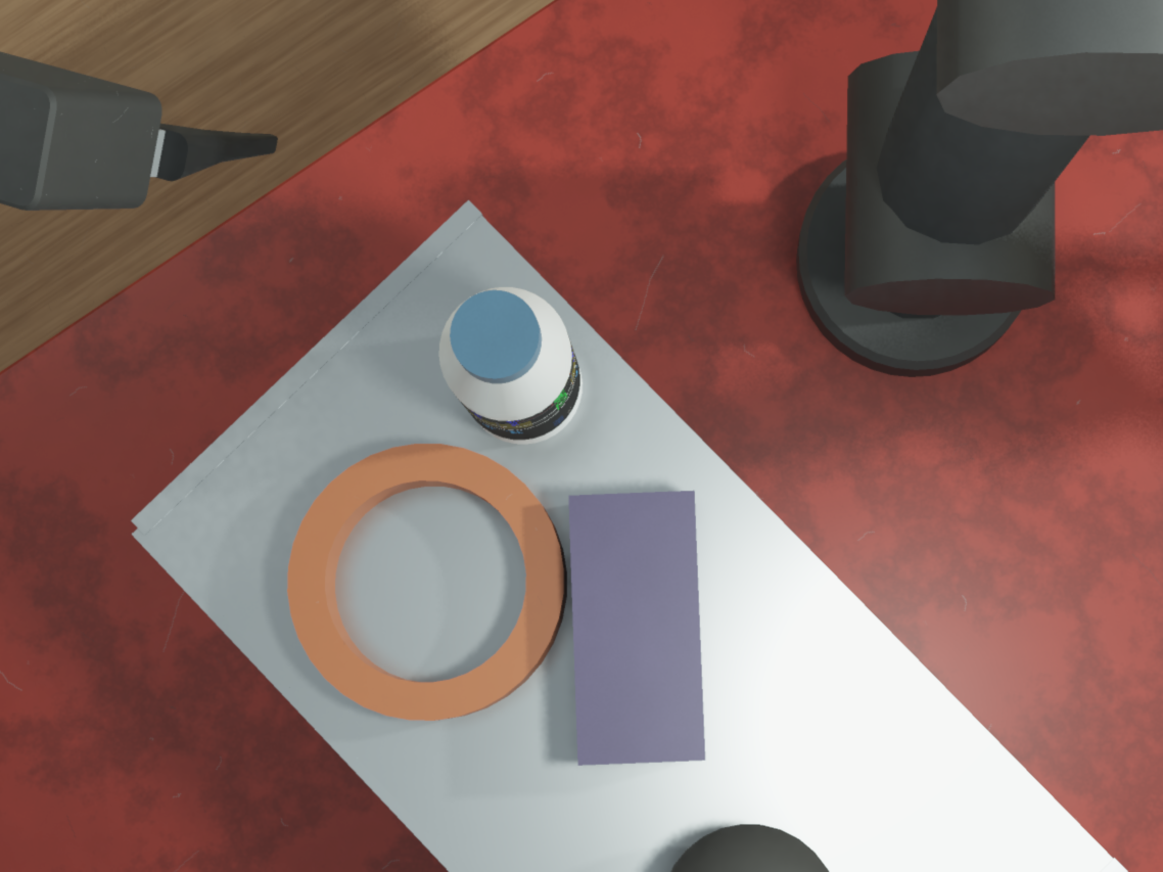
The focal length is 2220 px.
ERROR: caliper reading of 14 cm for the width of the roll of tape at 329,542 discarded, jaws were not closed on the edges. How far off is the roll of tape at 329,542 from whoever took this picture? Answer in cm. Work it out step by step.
Physical size: about 10.5 cm
Edge pixels: (287, 582), (566, 582)
Size in the image = 566 - 287 = 279 px
Distance = focal length * physical size / size in the image = 2220 * 10.5 / 279 = 83.5 cm
